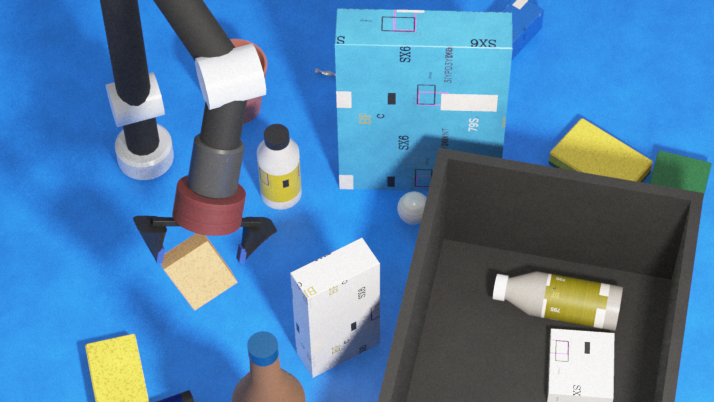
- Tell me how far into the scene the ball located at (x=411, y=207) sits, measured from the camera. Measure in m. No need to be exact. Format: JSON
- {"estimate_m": 2.2}
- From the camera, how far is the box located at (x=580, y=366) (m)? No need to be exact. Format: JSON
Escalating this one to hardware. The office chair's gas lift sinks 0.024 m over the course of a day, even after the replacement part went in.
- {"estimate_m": 2.1}
